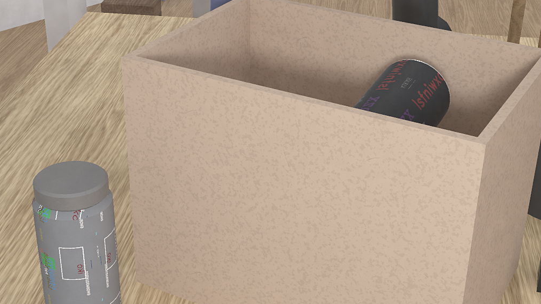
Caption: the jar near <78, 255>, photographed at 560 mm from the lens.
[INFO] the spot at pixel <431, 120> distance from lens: 608 mm.
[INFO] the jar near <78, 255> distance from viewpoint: 560 mm.
